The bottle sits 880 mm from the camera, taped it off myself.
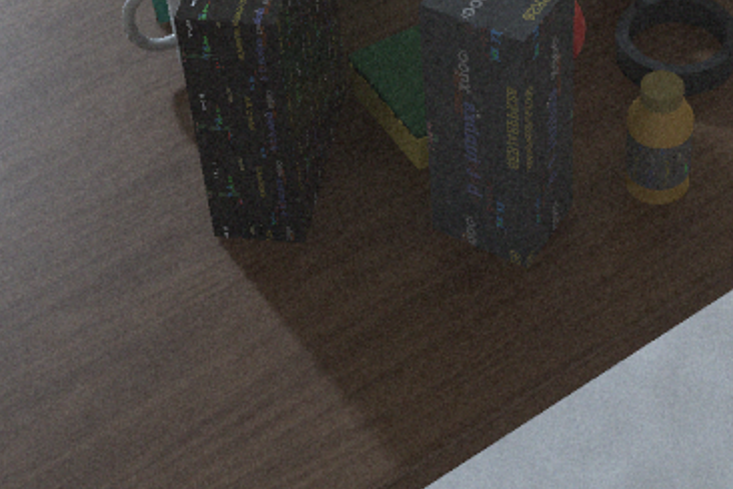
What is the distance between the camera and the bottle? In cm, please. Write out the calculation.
Depth ≈ 88.0 cm (from the question)
So the depth is 88.0 cm.
